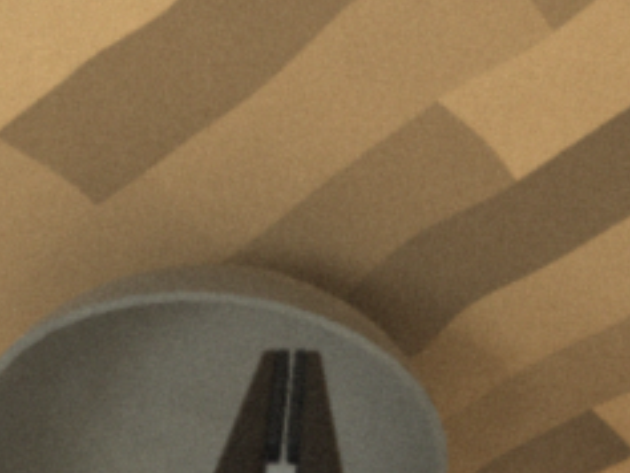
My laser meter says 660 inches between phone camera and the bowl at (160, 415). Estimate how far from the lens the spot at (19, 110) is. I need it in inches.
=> Roughly 8.8 inches.
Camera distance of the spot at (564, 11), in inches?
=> Roughly 7.9 inches.
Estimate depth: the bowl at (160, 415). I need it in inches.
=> About 11.3 inches, going by the photo. Is 660 inches a typo?
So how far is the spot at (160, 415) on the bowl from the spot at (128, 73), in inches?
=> Roughly 5.1 inches.
